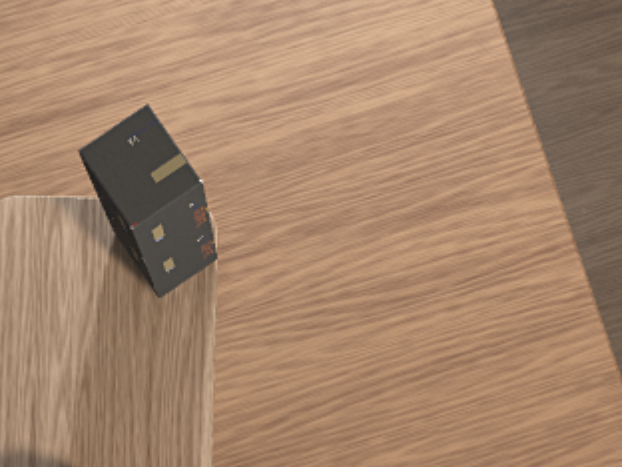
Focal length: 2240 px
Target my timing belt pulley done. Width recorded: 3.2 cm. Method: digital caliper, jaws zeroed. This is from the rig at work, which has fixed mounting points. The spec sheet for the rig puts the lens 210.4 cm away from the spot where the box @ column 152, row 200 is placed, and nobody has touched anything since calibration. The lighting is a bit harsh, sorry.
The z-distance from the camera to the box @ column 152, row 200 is 210.4 cm.
